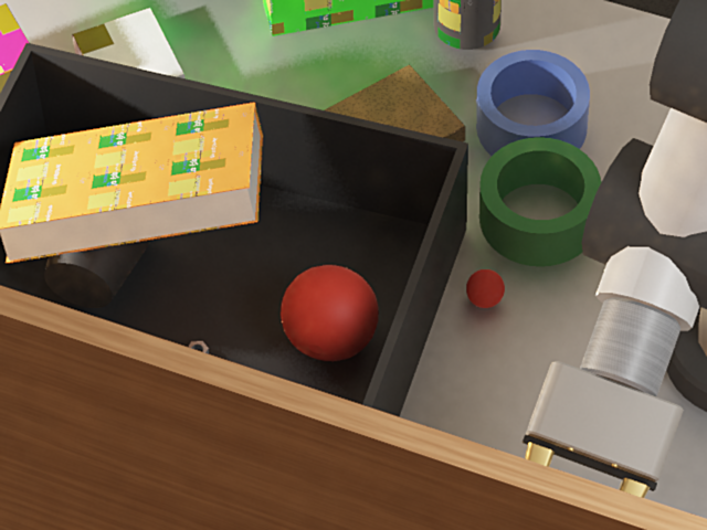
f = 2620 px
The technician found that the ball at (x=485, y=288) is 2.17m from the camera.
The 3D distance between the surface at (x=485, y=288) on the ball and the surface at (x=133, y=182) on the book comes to 0.31m.
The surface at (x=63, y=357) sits 1.64m from the camera.
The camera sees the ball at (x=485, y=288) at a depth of 2.17m.
